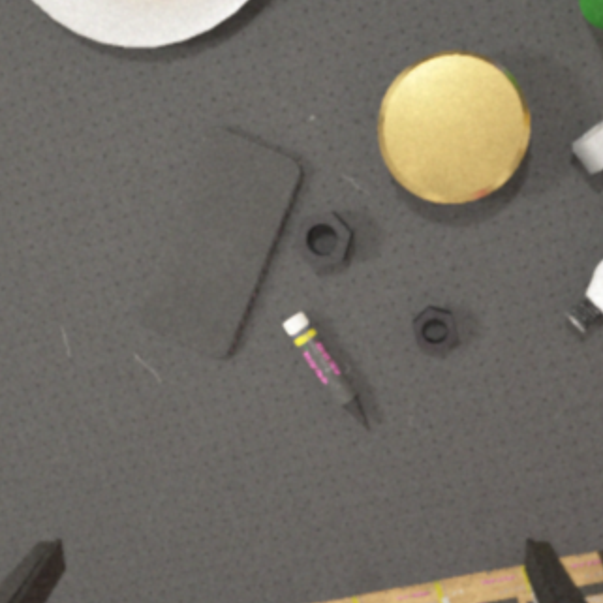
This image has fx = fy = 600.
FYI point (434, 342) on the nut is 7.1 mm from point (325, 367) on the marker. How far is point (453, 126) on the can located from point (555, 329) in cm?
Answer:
14.2cm
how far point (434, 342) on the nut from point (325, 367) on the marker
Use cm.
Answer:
I think there's been a mix-up: it looks like 7.1cm, not 7.1 mm.
